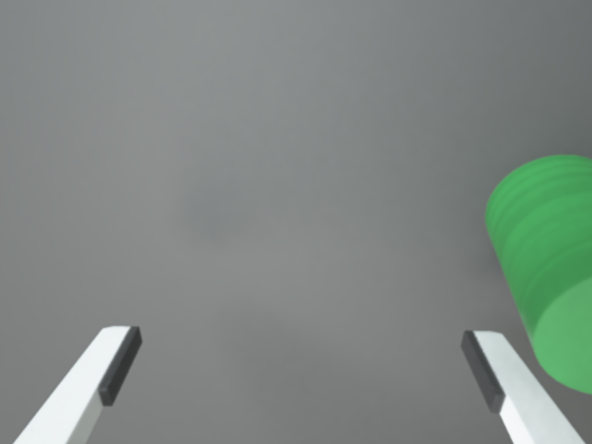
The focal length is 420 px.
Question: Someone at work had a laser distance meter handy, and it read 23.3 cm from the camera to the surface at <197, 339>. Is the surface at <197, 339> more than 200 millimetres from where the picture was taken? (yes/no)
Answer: Yes

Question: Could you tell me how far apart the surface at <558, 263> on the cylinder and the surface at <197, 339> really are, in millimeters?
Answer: 182 millimetres

